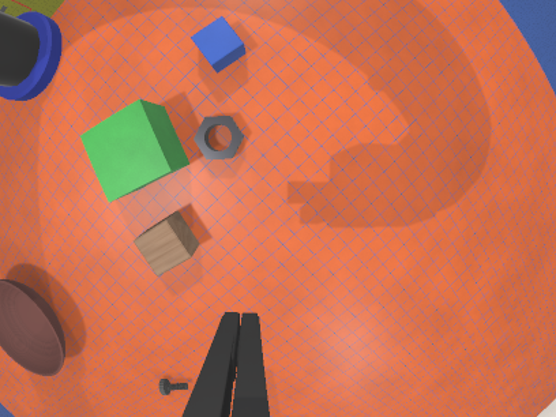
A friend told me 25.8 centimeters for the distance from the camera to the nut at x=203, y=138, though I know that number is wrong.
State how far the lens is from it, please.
21.7 centimeters

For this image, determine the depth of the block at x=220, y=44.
19.2 centimeters

